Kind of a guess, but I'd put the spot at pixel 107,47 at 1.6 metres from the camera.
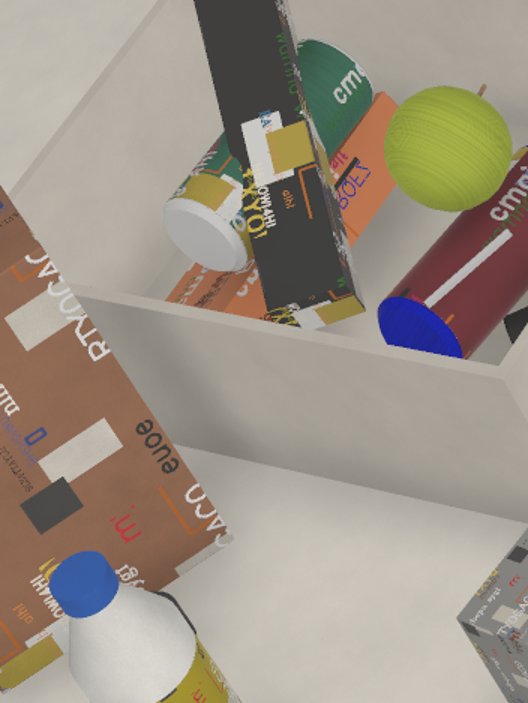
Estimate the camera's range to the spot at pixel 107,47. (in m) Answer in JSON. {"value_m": 2.46}
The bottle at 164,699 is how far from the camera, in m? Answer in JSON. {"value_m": 1.9}
